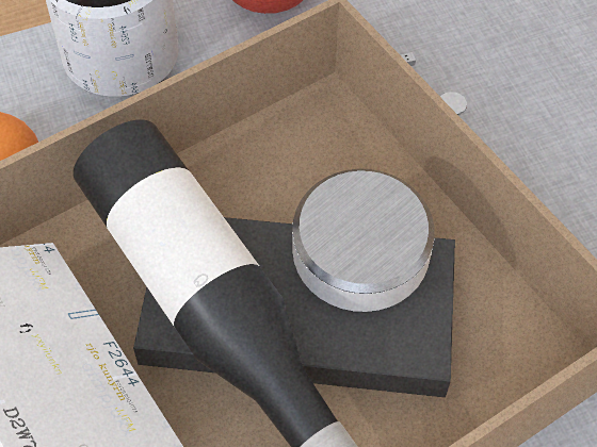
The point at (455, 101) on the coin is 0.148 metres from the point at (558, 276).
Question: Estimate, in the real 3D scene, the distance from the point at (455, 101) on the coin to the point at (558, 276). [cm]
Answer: 14.8 cm

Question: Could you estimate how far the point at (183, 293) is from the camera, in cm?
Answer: roughly 49 cm

